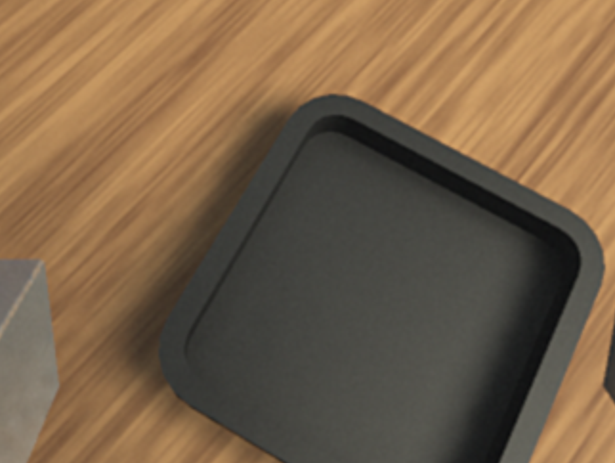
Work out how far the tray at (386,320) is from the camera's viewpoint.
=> 21.7cm
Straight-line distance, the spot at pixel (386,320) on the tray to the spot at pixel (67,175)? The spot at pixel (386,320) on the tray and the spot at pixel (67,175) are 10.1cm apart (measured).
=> 10.1cm
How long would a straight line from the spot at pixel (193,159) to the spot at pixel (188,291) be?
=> 4.6cm
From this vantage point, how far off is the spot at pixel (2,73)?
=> 22.9cm
